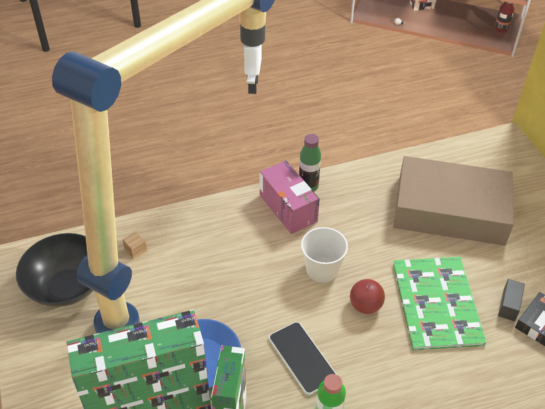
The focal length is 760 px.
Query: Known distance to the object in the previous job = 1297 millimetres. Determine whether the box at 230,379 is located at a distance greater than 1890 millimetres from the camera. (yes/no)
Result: No
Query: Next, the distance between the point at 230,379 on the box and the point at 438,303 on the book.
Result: 492 millimetres
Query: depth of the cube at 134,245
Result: 1520 millimetres
